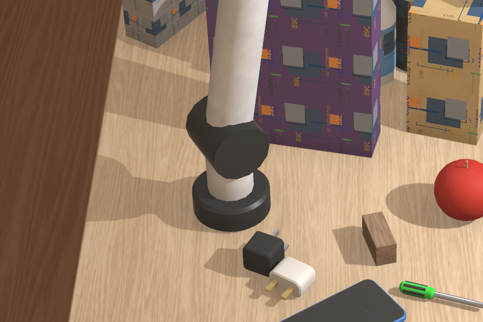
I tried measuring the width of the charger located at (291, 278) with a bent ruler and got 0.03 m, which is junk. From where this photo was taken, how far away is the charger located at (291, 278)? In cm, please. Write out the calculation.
Real span ≈ 4.5 cm
Endpoints: (271, 270), (307, 287)
Apparent span = √((307 − 271)² + (287 − 270)²) = 40 px
Focal length ≈ 1660 px
Depth = focal length × real span / apparent span = 1660 × 4.5 / 40 = 186.8 cm
